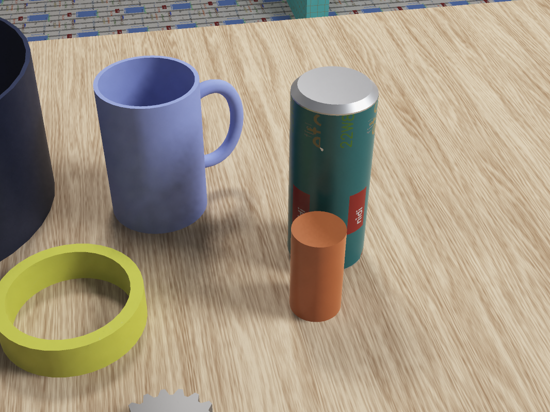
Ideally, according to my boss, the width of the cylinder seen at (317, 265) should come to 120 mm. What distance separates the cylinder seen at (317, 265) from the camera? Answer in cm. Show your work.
Physical size ≈ 3.2 cm
Edge pixels: (290, 264), (343, 268)
Size in the image = √((343 - 290)² + (268 - 264)²) = 53 px
Focal length ≈ 790 px
Distance = focal length · physical size / size in the image = 790 · 3.2 / 53 = 47.7 cm
